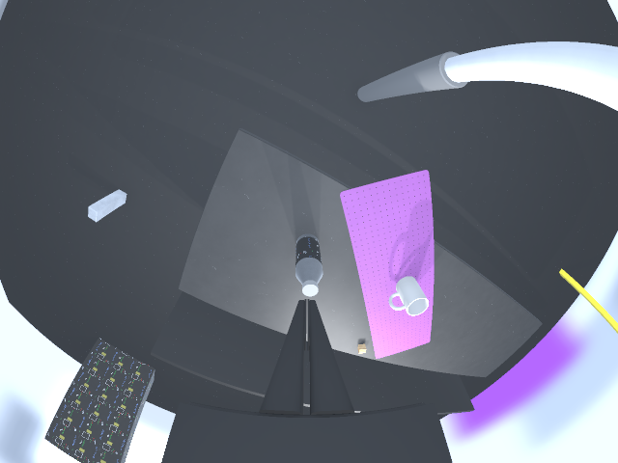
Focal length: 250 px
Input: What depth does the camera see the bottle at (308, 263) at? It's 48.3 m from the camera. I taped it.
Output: About 48.3 cm, going by the photo. Is 48.3 m a typo?
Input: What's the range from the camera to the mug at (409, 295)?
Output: approx. 60.4 cm
